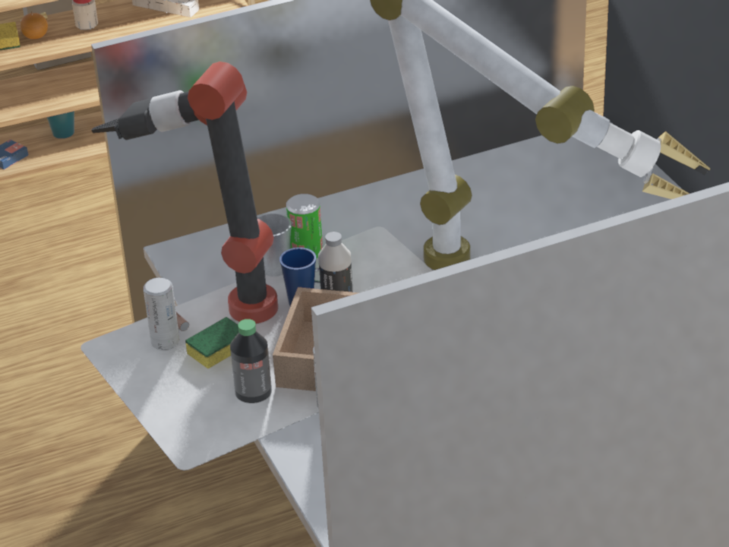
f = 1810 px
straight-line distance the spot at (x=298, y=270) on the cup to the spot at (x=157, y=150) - 0.49 m
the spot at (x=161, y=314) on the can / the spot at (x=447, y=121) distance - 0.94 m
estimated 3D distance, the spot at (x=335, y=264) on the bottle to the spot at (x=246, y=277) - 0.17 m
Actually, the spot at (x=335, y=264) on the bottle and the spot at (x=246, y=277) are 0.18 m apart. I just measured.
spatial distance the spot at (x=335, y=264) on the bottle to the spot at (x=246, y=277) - 0.18 m
